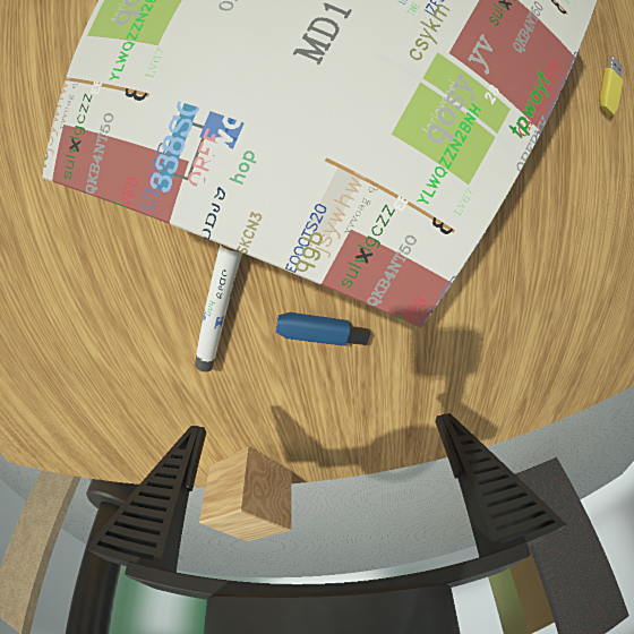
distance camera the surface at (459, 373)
20 cm.
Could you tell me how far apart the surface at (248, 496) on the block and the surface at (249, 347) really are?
11.3 cm.
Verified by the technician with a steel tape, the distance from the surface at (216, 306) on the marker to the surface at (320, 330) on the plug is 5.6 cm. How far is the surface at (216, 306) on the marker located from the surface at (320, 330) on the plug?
5.6 cm.
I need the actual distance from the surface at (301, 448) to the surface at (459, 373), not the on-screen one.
13.7 cm.
